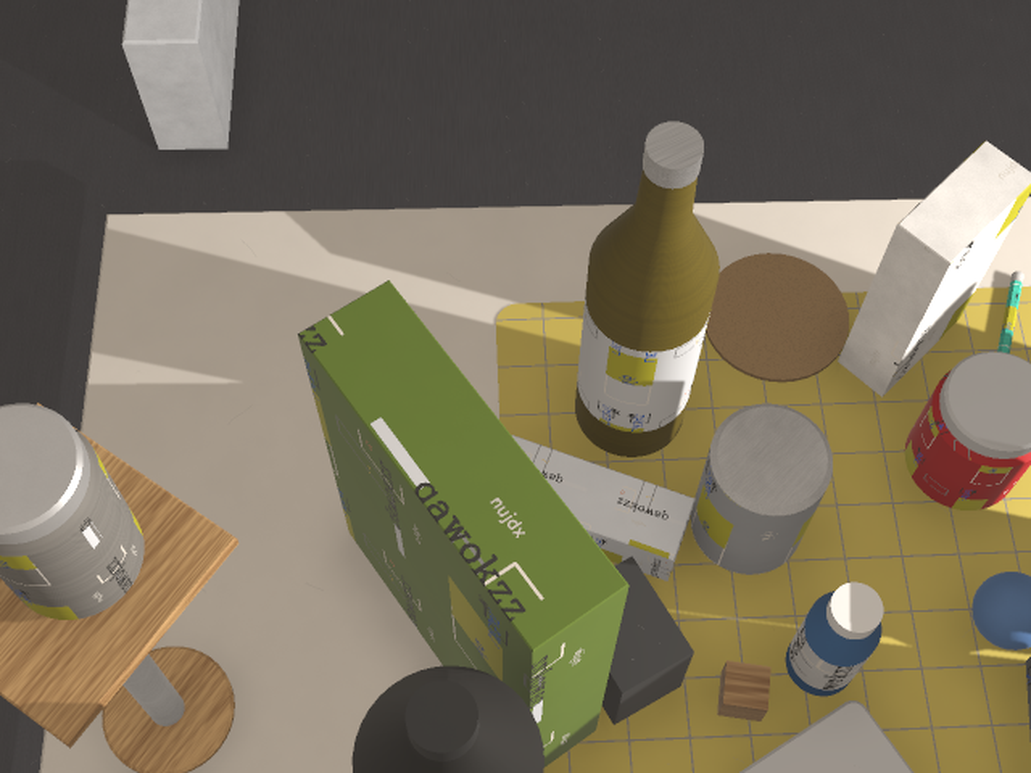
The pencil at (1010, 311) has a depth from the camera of 1.03m.
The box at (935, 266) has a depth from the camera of 0.87m.
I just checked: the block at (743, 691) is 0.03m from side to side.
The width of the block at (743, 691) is 0.03m.
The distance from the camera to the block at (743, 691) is 0.94m.
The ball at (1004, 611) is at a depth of 0.94m.
